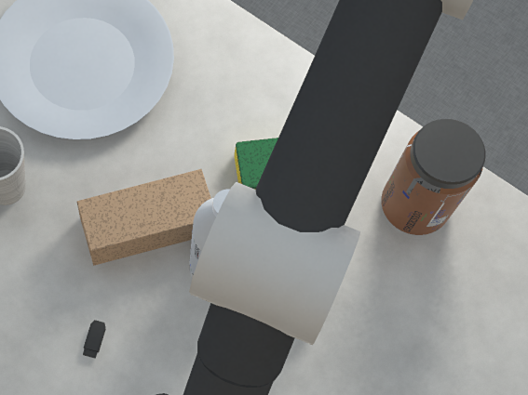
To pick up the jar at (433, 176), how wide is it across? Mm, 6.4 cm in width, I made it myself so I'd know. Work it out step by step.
True span = 6.4 cm (as stated)
Answer: 6.4 cm
